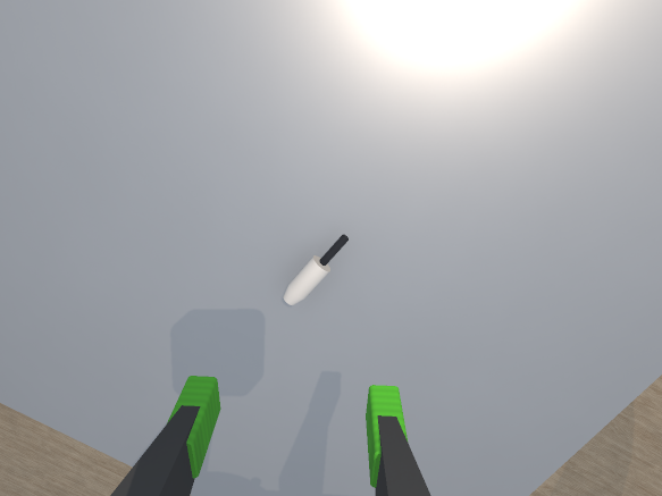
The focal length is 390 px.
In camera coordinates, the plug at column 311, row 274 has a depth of 18.5 cm.
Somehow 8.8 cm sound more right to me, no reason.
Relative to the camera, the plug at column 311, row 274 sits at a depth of 18.5 cm.
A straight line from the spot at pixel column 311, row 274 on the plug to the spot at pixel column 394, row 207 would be 5 cm long.
